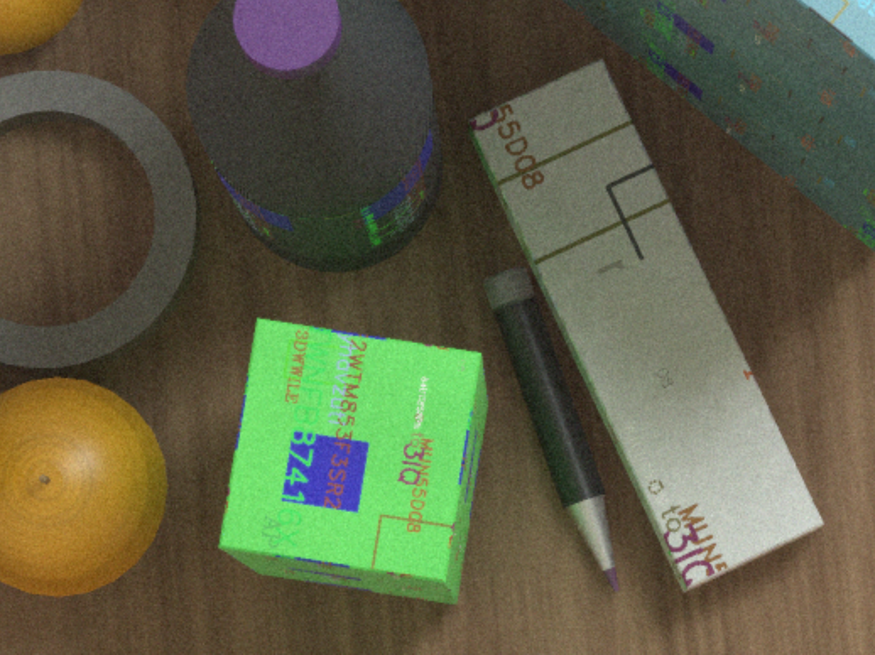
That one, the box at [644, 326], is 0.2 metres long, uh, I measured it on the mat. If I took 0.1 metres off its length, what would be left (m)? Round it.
0.1 metres
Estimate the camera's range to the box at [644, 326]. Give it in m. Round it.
about 1.6 metres
